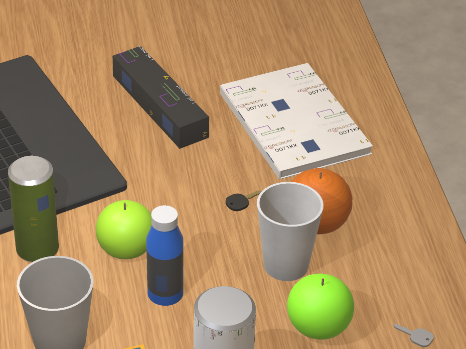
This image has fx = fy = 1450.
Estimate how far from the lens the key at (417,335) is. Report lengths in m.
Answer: 1.66
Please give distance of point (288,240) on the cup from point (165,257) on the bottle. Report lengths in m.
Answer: 0.15
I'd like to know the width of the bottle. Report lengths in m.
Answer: 0.04
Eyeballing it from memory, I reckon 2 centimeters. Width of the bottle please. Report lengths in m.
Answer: 0.04
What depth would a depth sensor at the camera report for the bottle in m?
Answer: 1.66
